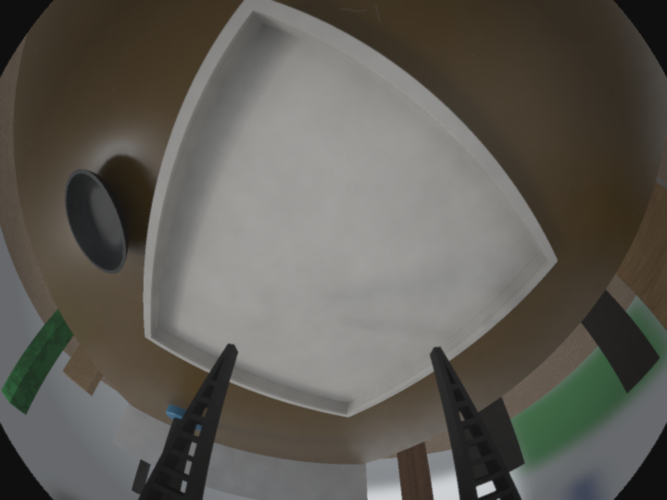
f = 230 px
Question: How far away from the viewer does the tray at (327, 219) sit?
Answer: 11.6 cm

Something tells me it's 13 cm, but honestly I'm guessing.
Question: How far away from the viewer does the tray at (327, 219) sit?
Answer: 11.6 cm

